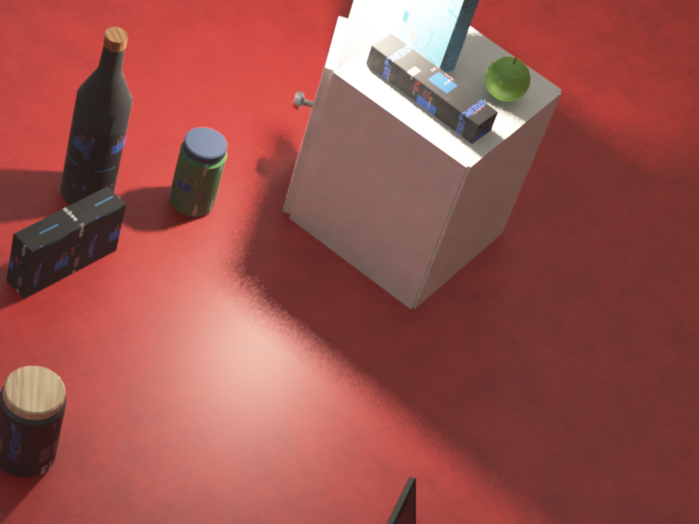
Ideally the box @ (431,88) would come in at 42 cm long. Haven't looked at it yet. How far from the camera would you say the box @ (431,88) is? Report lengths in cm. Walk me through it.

Physical span ≈ 19.6 cm
Opposite edges: (374, 44), (489, 131)
Apparent span = √((489 − 374)² + (131 − 44)²) = 144 px
Focal length ≈ 1950 px
Depth = focal length × physical span / apparent span = 1950 × 19.6 / 144 = 265.4 cm
